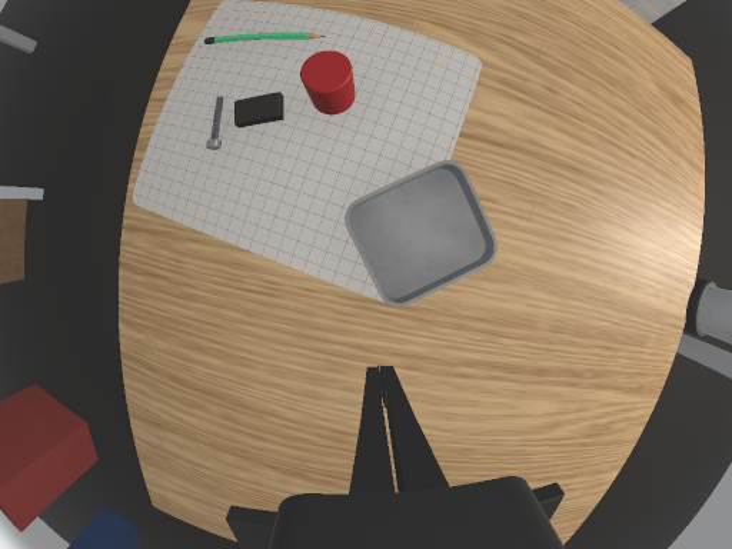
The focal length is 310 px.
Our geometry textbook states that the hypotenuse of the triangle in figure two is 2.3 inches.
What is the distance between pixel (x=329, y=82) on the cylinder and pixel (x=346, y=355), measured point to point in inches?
10 inches

